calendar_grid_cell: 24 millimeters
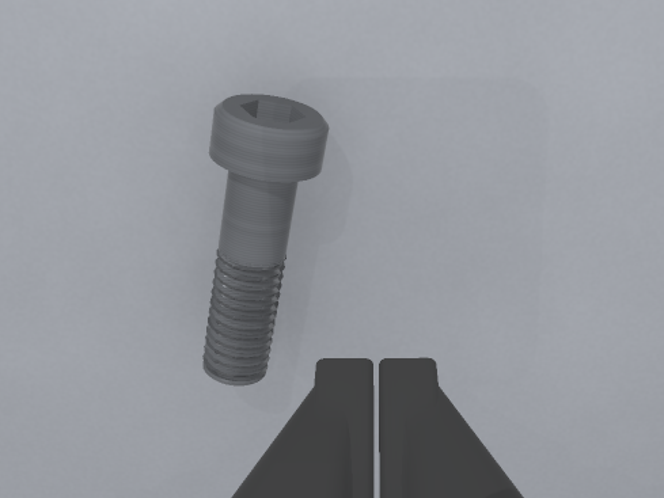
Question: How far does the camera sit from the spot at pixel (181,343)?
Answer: Relative to the camera, the spot at pixel (181,343) sits at a depth of 161 millimeters.

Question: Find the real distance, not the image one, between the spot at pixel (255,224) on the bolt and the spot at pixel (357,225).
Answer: The vector from the spot at pixel (255,224) on the bolt to the spot at pixel (357,225) has a length of 20 millimeters.

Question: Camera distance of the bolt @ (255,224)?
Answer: The camera depth at the bolt @ (255,224) is 138 millimeters.

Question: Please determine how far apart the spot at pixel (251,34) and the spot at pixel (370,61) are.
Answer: Between the spot at pixel (251,34) and the spot at pixel (370,61), the distance is 17 millimeters.

